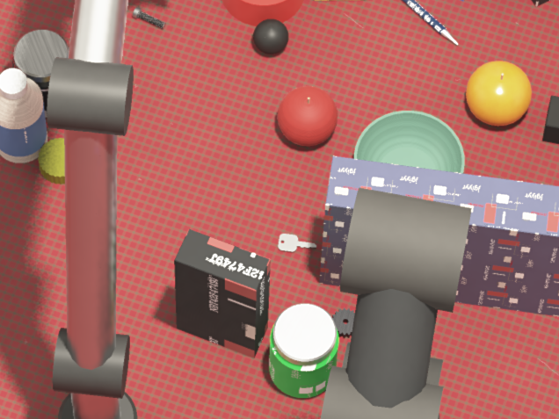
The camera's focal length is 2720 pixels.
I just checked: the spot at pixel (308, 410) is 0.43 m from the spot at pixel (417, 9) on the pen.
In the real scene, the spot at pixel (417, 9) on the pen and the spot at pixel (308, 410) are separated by 0.43 m, point to point.
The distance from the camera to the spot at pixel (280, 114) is 2.56 m.
